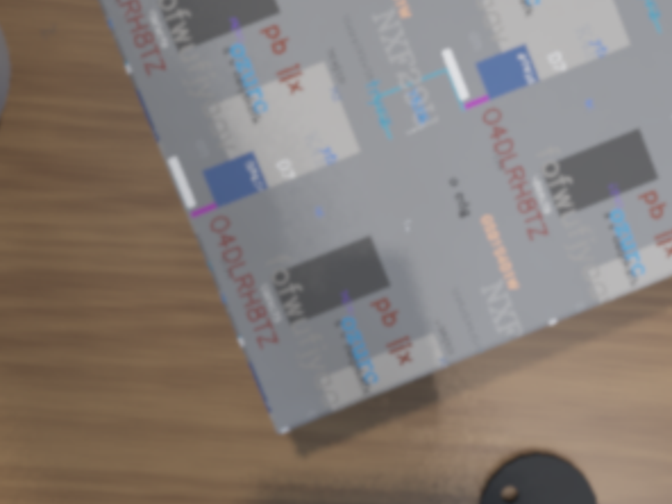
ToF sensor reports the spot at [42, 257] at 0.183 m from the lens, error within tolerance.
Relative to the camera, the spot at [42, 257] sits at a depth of 0.183 m.
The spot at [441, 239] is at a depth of 0.135 m.
